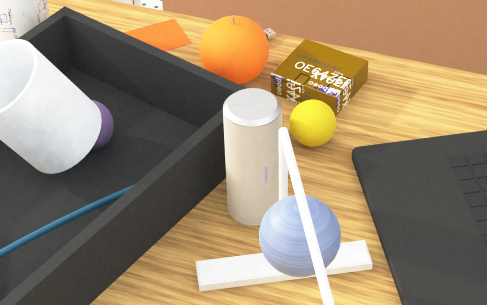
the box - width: 89 millimetres
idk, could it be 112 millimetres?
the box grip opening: 89 millimetres
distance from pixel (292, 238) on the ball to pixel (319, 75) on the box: 365 millimetres
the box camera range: 1229 millimetres
